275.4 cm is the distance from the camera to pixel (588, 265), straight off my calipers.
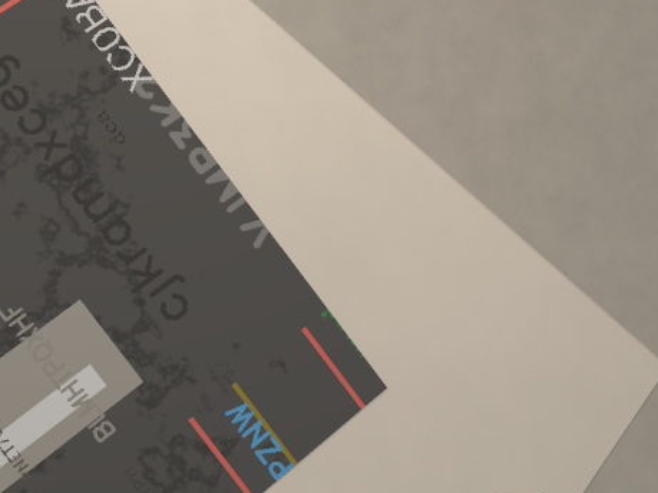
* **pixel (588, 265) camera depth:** 275.4 cm
